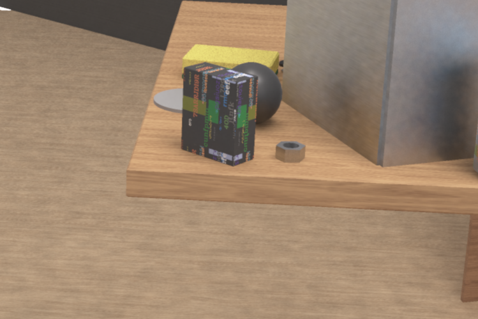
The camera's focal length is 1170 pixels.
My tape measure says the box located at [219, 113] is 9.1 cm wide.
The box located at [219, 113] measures 9.1 cm across.
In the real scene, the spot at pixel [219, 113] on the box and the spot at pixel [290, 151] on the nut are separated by 9.9 cm, point to point.
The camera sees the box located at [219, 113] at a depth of 137.6 cm.
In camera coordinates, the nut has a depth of 139.8 cm.
